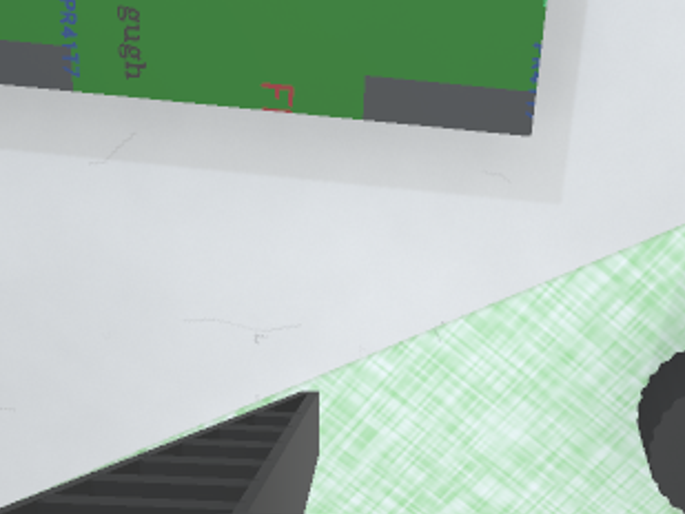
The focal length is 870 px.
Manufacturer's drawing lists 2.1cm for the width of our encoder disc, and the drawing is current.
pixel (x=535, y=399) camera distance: 23.5cm
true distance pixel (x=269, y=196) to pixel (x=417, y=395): 6.8cm
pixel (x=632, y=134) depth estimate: 20.7cm
